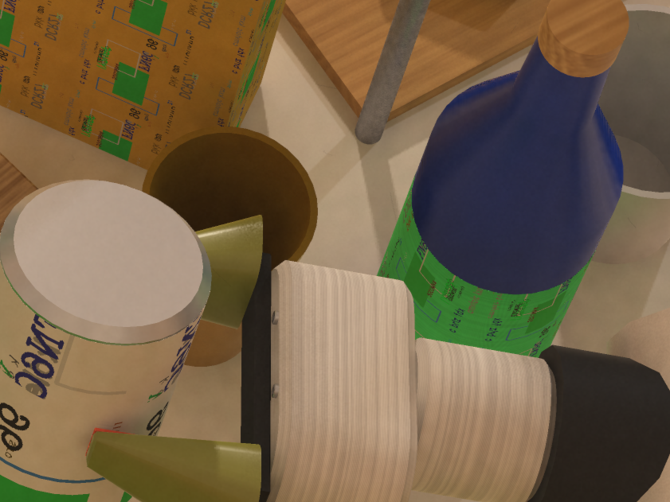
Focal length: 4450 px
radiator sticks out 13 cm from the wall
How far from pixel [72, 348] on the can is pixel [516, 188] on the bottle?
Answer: about 23 cm
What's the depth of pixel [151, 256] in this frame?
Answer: about 152 cm
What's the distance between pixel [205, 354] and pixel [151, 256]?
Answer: about 31 cm
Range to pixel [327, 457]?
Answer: about 152 cm
